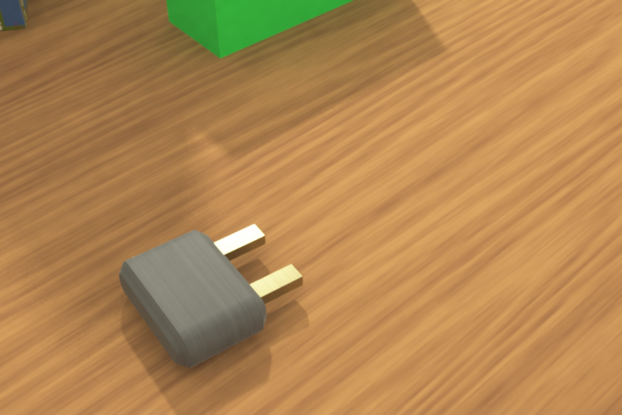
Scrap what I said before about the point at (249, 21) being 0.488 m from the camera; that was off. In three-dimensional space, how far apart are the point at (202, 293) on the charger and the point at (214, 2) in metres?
0.149
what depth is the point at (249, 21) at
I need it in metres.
0.381
